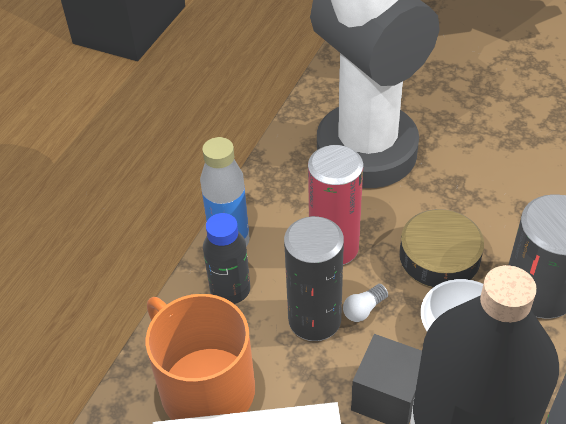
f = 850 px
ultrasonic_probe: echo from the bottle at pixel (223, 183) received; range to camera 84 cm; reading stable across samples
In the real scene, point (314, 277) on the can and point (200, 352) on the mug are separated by 15 cm, point to point.
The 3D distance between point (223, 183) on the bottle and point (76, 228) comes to 100 cm.
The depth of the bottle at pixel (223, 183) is 84 cm.
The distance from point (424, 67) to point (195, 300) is 51 cm.
